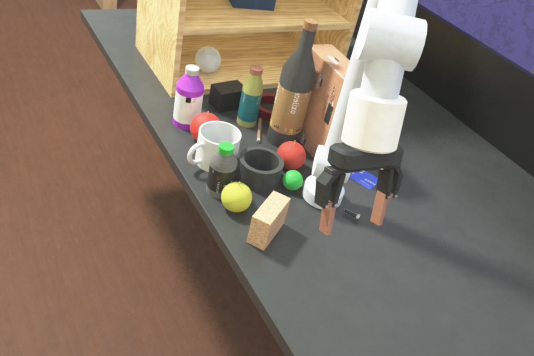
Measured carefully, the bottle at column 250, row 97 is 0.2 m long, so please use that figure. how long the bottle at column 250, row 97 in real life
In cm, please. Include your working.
Real span ≈ 20.0 cm (as stated)
Answer: 20.0 cm
